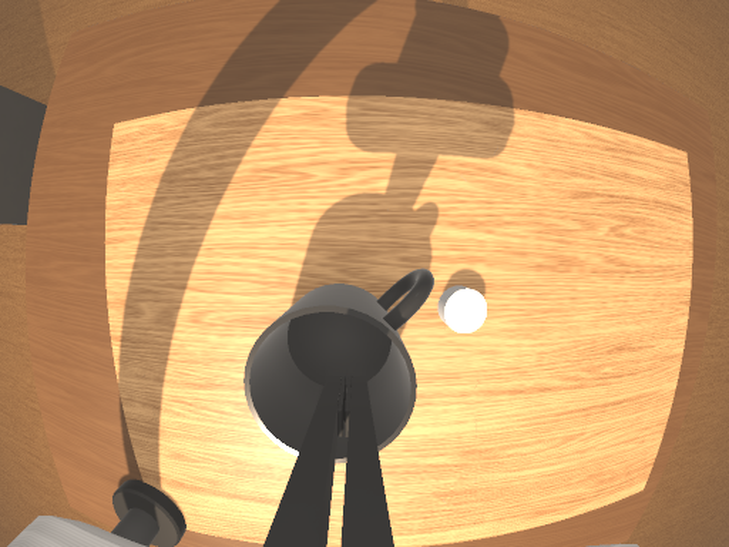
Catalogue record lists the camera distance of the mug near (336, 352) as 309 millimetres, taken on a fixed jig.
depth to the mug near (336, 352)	309 millimetres
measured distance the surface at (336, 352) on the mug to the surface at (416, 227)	135 millimetres
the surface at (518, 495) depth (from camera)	332 millimetres
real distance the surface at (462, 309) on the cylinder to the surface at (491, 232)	81 millimetres
